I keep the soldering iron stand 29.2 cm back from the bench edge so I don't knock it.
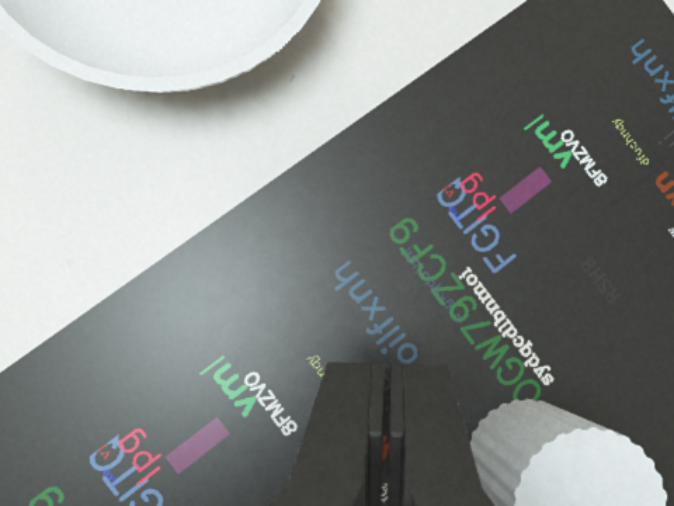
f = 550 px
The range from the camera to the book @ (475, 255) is 12.8 cm.
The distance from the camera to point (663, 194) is 13.1 cm.
